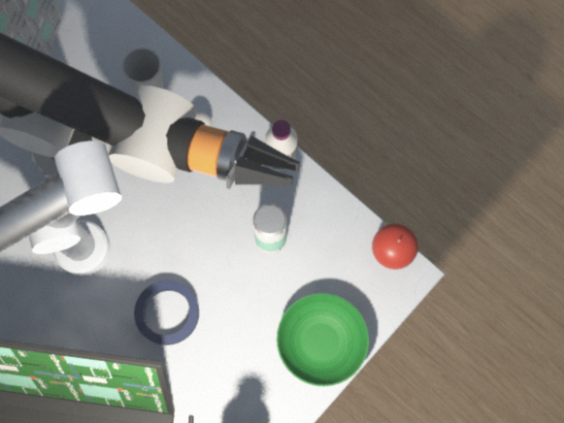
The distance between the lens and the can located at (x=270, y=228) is 1.126m.
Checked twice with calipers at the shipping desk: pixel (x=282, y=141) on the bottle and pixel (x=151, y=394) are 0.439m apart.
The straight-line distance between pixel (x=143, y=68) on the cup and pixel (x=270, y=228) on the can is 0.404m.
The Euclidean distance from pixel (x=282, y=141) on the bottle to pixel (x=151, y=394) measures 0.439m.
